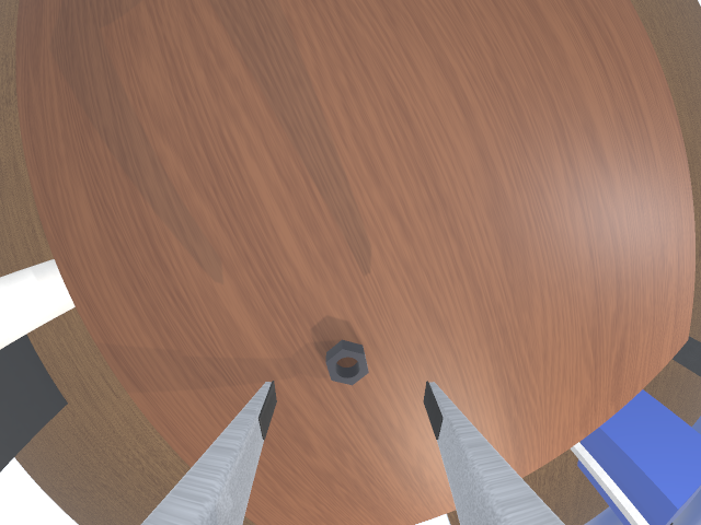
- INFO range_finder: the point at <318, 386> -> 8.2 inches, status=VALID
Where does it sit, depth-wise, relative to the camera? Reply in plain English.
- The point at <318, 386> has a depth from the camera of 8.2 inches.
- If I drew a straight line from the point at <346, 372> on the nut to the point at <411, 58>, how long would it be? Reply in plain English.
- Going straight from the point at <346, 372> on the nut to the point at <411, 58> covers 8.4 inches.
